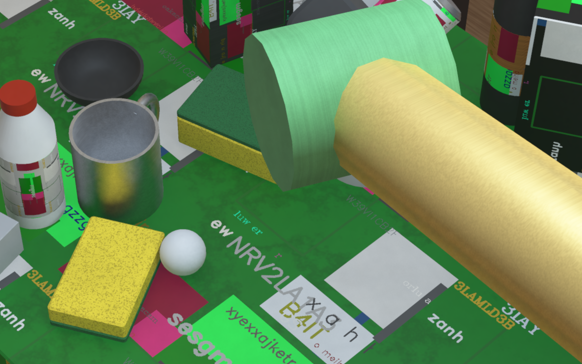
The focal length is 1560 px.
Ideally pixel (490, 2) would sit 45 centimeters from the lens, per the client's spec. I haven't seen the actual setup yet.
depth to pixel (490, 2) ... 294 centimeters
